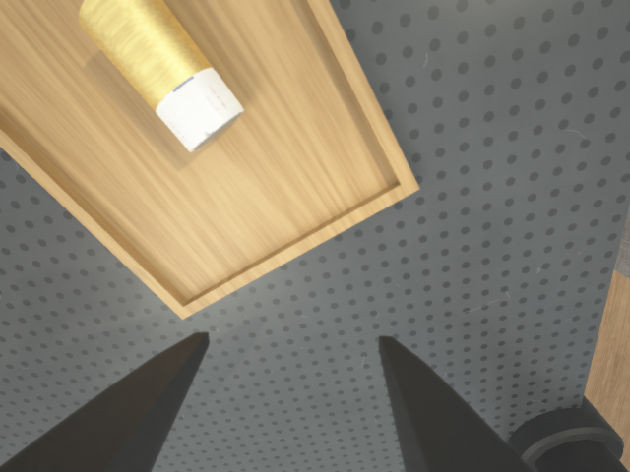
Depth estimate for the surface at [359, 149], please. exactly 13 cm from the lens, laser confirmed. 13 cm
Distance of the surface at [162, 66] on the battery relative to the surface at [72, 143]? 6.6 cm
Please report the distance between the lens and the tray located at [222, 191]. 13.8 cm
